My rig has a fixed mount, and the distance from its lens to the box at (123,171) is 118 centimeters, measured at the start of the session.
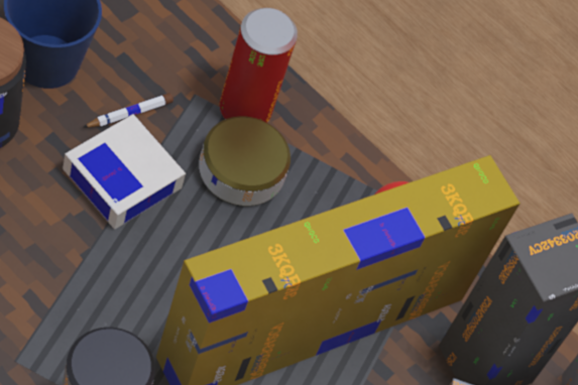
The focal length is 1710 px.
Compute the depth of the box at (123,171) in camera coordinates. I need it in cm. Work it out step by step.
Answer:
Distance from the camera = 118.0 cm, as given
Answer: 118.0 cm
